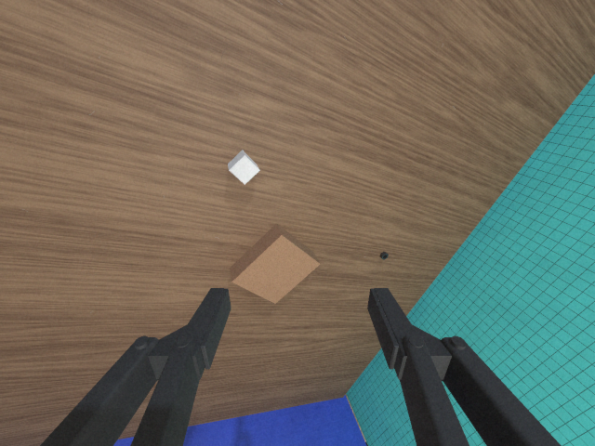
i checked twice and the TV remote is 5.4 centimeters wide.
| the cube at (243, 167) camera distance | 25.9 centimeters. |
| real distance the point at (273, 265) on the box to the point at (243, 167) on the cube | 14.3 centimeters. |
